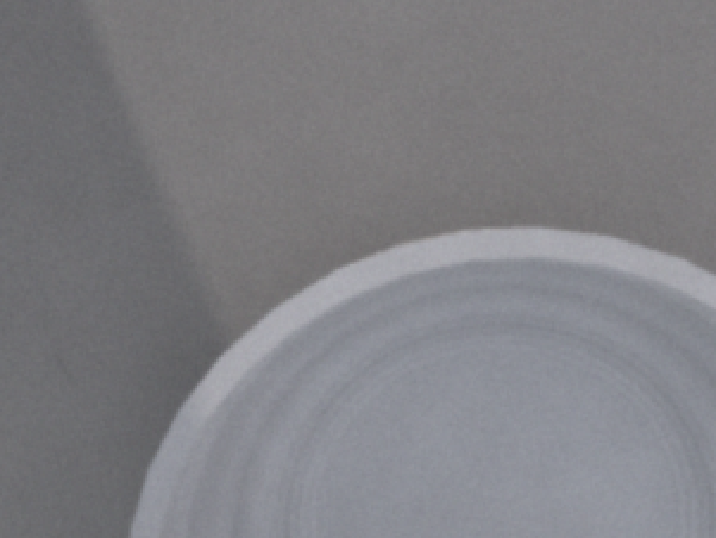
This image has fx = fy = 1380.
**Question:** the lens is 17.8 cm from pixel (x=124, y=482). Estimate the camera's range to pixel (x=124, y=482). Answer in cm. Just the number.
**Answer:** 17.8

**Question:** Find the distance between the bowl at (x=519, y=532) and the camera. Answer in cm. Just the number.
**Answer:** 17.5

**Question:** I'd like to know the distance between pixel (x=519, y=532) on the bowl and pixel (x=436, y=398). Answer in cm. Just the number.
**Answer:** 2

